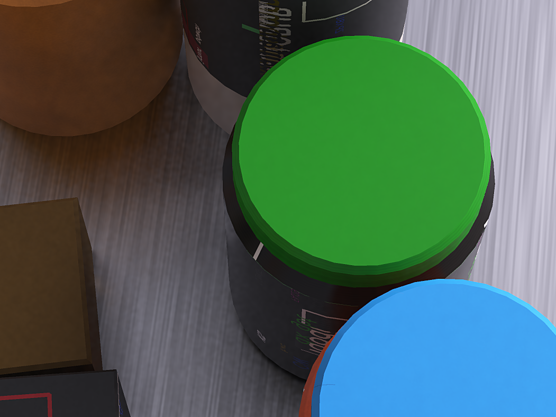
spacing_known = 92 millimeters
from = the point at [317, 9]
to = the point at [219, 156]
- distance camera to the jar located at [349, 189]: 404 millimeters
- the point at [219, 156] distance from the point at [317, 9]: 92 millimeters
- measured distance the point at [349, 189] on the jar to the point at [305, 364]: 77 millimeters
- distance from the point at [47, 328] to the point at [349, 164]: 93 millimeters
